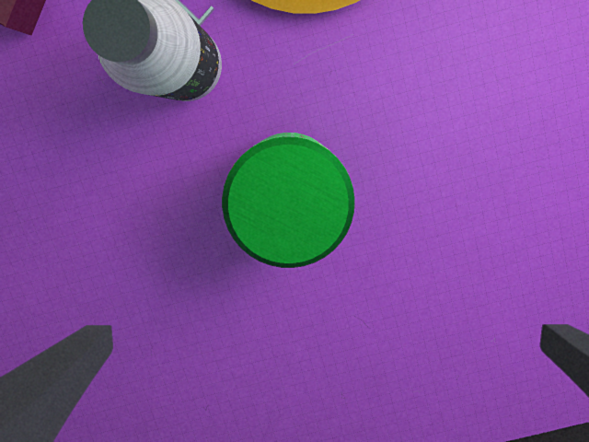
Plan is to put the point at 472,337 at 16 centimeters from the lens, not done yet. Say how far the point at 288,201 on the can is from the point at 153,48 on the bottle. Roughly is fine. The 3D distance between the point at 288,201 on the can and the point at 153,48 on the bottle comes to 10 centimeters.
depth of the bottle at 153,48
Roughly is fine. The distance between the lens and the bottle at 153,48 is 23 centimeters.
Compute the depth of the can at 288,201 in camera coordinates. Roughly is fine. The camera sees the can at 288,201 at a depth of 27 centimeters.
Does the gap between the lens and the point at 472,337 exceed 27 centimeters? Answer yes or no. yes
